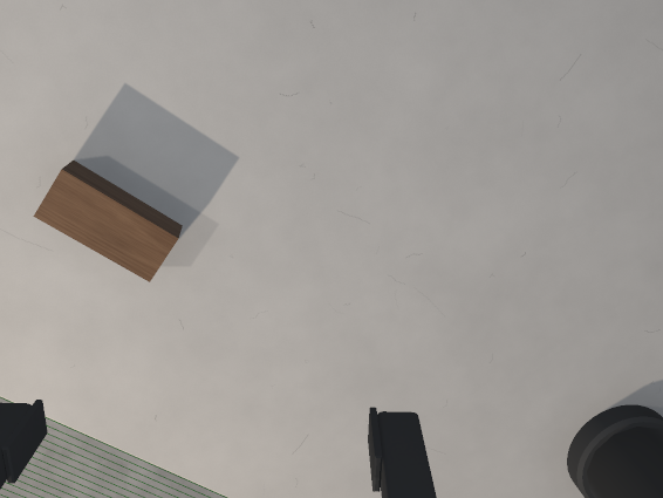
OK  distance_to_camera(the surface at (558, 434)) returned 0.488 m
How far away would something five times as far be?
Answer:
2.44 m
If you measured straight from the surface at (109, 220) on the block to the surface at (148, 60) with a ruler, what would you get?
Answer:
0.094 m
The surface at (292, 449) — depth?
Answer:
0.463 m
